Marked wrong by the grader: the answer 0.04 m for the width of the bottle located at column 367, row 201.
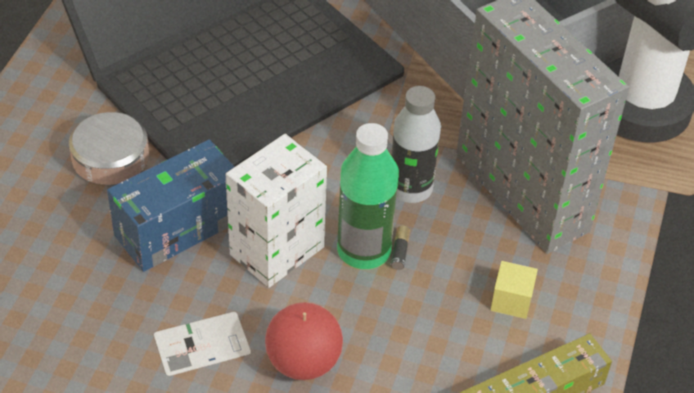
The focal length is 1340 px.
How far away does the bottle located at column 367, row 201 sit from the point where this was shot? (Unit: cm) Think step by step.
Physical size ≈ 5.6 cm
Edges: (340, 194), (395, 198)
Size in pixels = √((395 - 340)² + (198 - 194)²) = 55 px
Distance from the camera = focal length · physical size / size in pixels = 1340 · 5.6 / 55 = 136.4 cm
